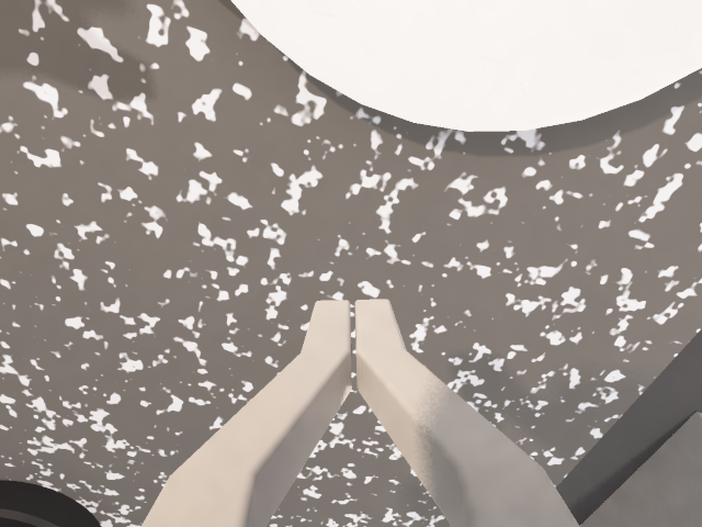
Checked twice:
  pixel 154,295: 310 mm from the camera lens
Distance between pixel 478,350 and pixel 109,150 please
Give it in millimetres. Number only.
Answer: 248
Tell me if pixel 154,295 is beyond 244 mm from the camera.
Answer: yes
